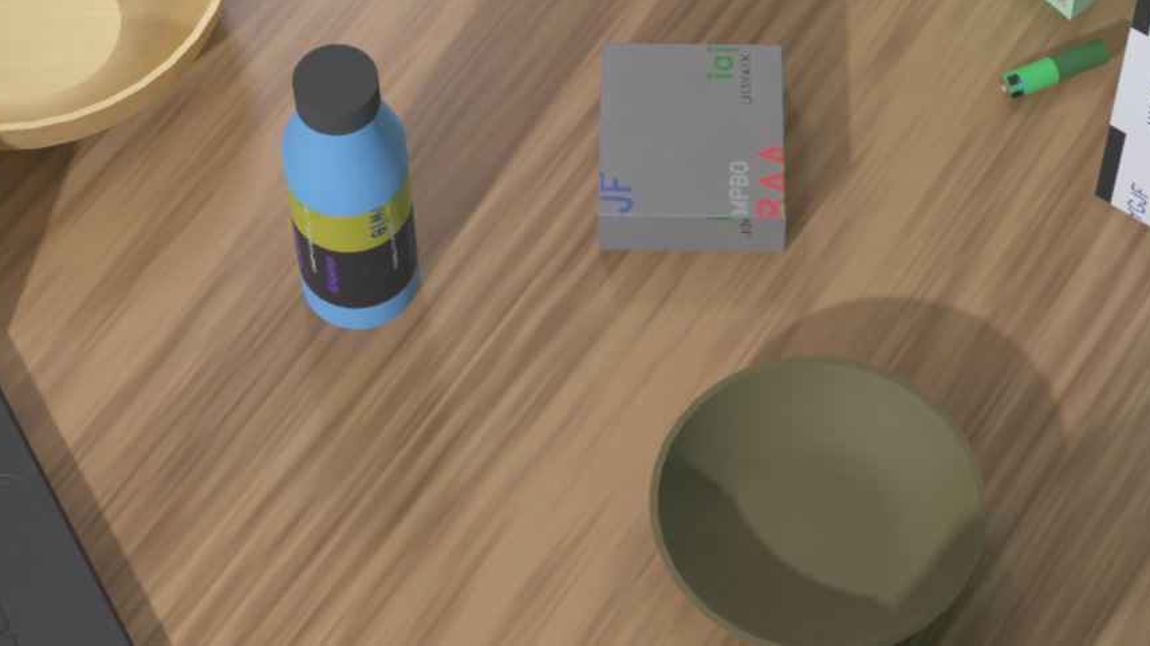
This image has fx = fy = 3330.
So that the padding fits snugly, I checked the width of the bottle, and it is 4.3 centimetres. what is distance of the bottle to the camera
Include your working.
Actual size = 4.3 cm, as given
Edges: (289, 193), (409, 179)
Apparent size = √((409 − 289)² + (193 − 179)²) = 121 px
Depth = focal length × actual size ÷ apparent size = 3330 × 4.3 ÷ 121 = 118.3 cm
